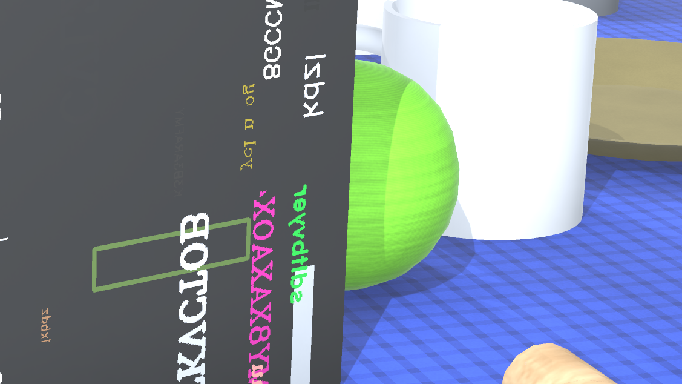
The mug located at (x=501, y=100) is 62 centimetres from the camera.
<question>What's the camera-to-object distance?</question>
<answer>62 centimetres</answer>
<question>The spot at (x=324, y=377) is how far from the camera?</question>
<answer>About 50.1 centimetres</answer>
